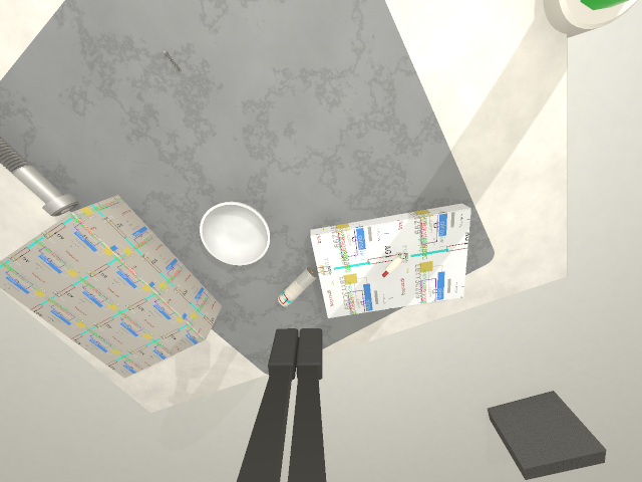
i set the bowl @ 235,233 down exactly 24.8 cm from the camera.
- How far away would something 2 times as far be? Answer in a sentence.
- That comes to 49.6 cm.
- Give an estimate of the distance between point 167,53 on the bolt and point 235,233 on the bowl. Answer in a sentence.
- The distance from point 167,53 on the bolt to point 235,233 on the bowl is 14.8 cm.
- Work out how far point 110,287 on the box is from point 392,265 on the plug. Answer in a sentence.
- Taking depth into account, point 110,287 on the box and point 392,265 on the plug are 25.3 cm apart.
